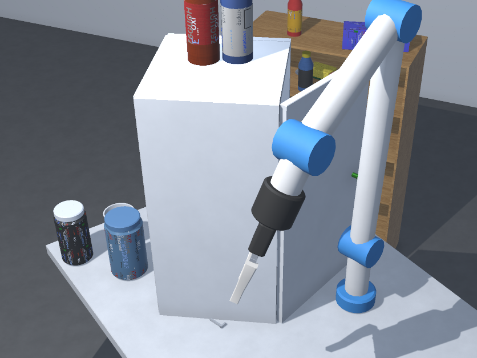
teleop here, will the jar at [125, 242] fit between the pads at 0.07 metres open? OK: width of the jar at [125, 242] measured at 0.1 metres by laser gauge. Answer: no
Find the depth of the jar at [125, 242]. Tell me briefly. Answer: Depth: 1.95 metres.
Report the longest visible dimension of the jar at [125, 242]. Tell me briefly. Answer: 0.21 metres.
